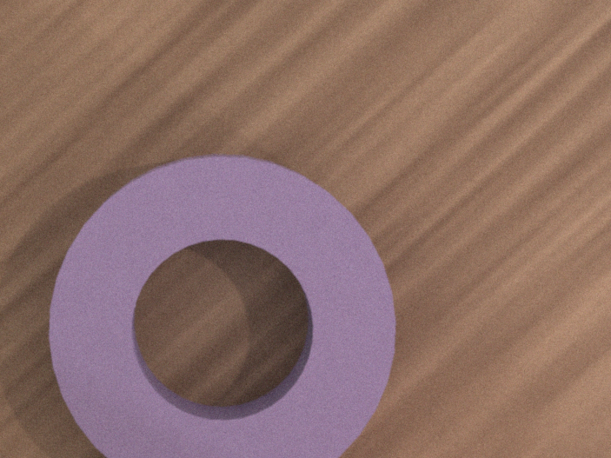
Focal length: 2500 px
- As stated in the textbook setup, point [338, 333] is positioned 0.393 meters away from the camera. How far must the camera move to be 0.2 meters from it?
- 0.193 meters
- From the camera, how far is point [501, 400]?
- 0.412 meters
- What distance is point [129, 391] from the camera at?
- 0.392 meters
